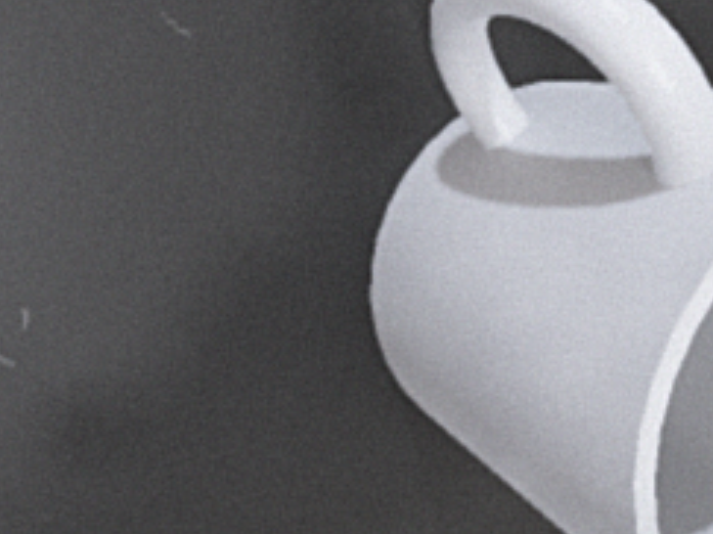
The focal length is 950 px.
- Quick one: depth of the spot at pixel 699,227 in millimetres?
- The camera is 131 mm from the spot at pixel 699,227.
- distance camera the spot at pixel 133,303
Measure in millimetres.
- Close to 200 mm.
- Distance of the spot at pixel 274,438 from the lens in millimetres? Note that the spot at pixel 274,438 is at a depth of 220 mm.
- The depth is 220 mm.
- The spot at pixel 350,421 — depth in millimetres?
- It's 226 mm away.
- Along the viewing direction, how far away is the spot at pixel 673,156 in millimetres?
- 139 mm.
